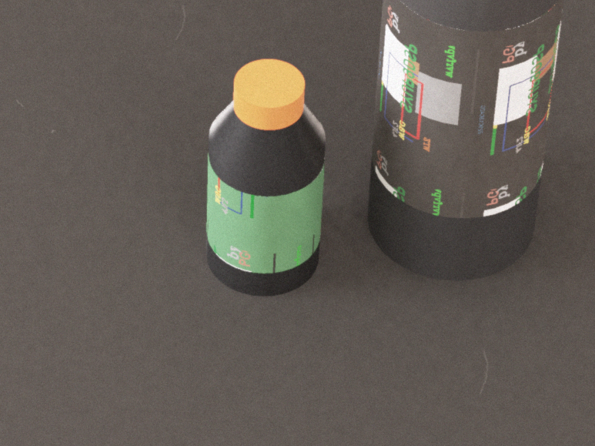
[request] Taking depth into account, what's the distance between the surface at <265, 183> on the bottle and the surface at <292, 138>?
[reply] About 0.02 m, straight-line.
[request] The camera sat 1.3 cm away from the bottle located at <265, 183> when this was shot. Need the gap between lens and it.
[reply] 1.3 cm can't be right. It looks like about 1.34 m.
